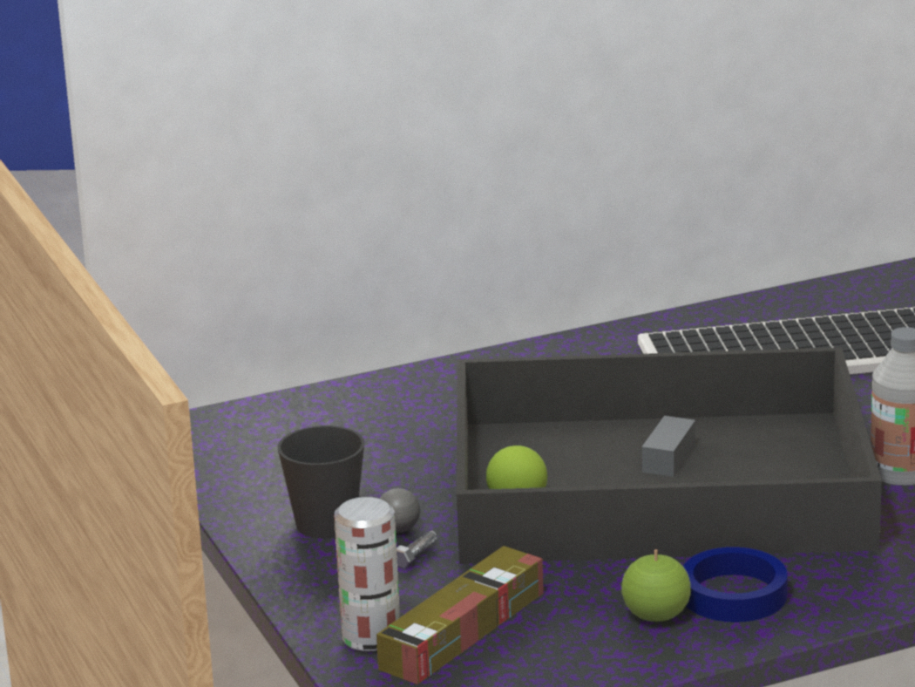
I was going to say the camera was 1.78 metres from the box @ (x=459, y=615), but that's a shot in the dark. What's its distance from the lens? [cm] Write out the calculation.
Actual span ≈ 5.7 cm
Edges: (442, 589), (478, 640)
Span in the image = √((478 − 442)² + (640 − 589)²) = 62 px
Focal length ≈ 2700 px
Depth = focal length × actual span / span in the image = 2700 × 5.7 / 62 = 248.2 cm
